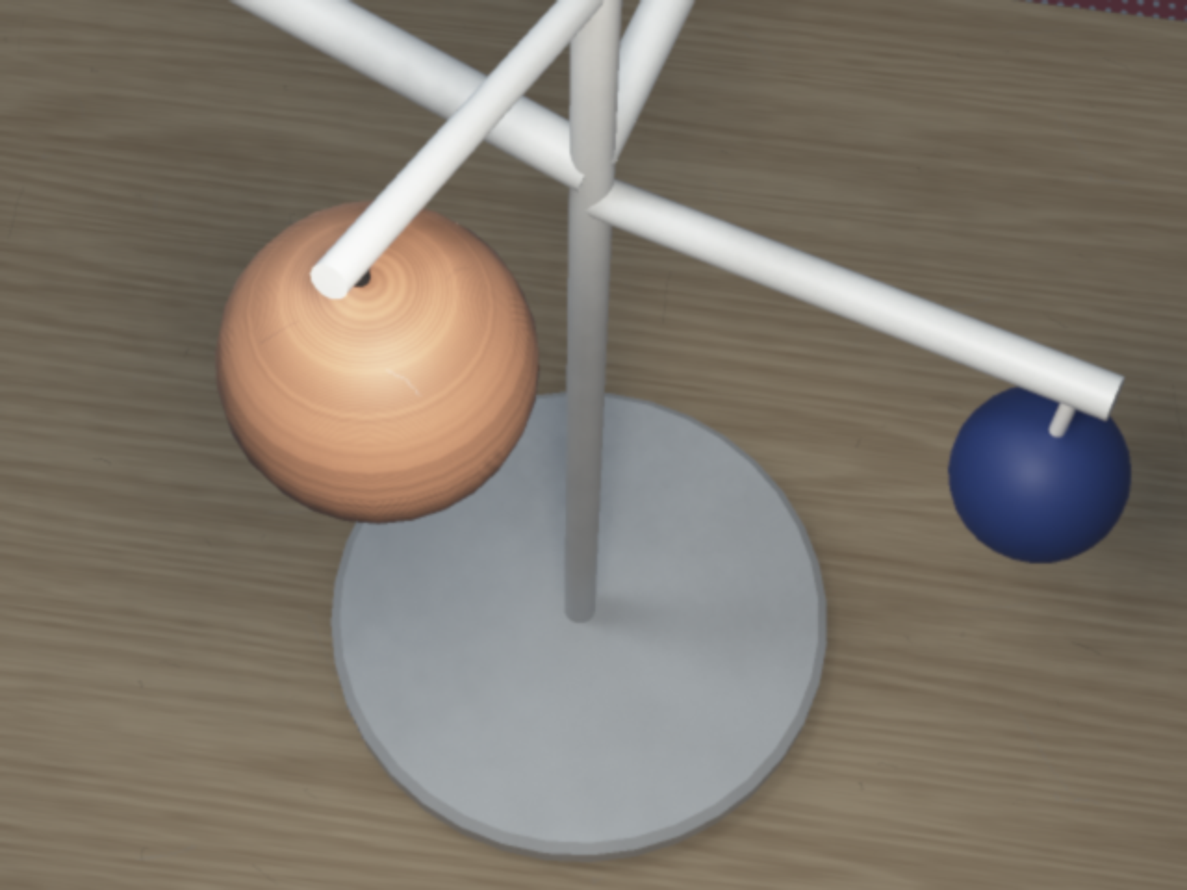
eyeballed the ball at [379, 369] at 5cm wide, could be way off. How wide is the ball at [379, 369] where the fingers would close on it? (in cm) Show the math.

Depth: about 38.9 cm
Endpoints: (217, 339), (536, 387)
Size in the image = sqrt((536 - 217)^2 + (387 - 339)^2) = 323 px
Focal length: about 2270 px
True size = depth * size in the image / focal length = 38.9 * 323 / 2270 = 5.5 cm
